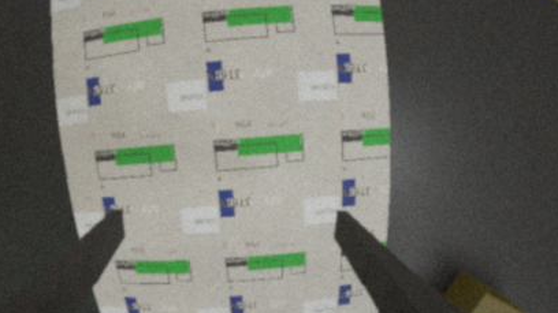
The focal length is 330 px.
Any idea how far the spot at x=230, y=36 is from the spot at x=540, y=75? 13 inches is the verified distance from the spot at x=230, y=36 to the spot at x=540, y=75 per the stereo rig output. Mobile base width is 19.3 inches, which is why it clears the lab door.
13 inches
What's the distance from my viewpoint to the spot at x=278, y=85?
9.9 inches
